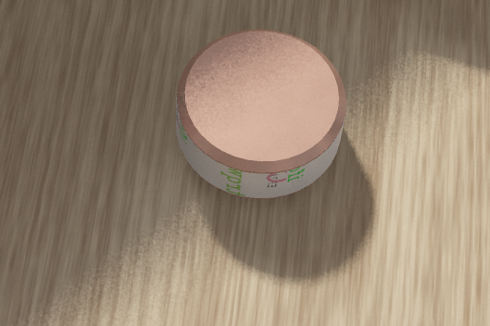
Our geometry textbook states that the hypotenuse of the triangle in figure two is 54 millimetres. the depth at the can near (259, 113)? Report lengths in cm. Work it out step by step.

Real span ≈ 8.4 cm
Edges: (176, 114), (345, 114)
Span in the image = 345 - 176 = 169 px
Focal length ≈ 1530 px
Distance from the camera = focal length · real span / span in the image = 1530 · 8.4 / 169 = 76.0 cm
